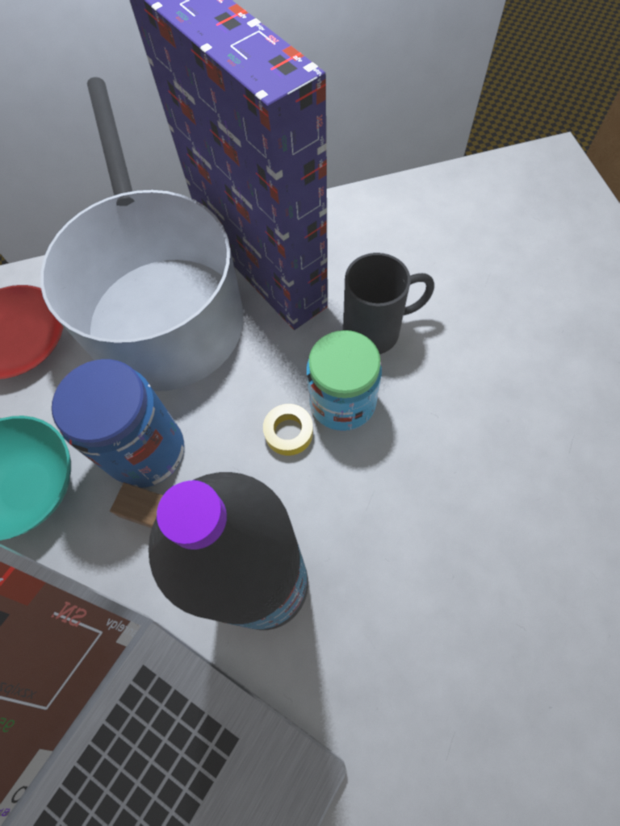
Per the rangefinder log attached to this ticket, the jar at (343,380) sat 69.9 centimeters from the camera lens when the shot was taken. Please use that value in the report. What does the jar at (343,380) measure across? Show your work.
Depth ≈ 69.9 cm (your figure)
Endpoints: (307, 380), (379, 380)
Span in pixels = 379 − 307 = 72 px
Focal length ≈ 530 px
Actual span = depth × span in pixels / focal length = 69.9 × 72 / 530 = 9.5 cm
